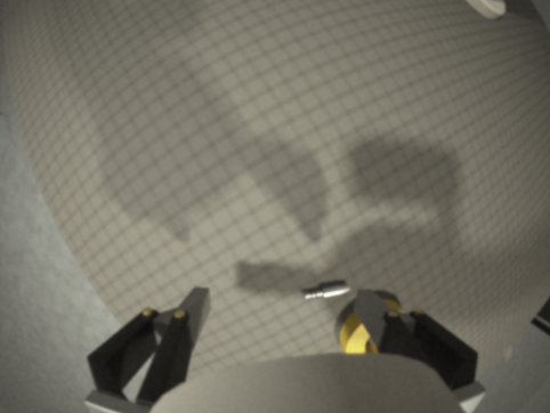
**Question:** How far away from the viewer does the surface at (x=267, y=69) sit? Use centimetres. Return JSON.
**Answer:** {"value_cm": 15.6}

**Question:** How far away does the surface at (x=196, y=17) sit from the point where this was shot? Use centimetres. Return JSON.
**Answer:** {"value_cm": 14.6}

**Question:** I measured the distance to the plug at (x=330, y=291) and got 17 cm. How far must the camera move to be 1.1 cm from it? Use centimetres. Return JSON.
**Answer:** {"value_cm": 15.9}

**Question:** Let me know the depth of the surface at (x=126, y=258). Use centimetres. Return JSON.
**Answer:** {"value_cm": 16.5}

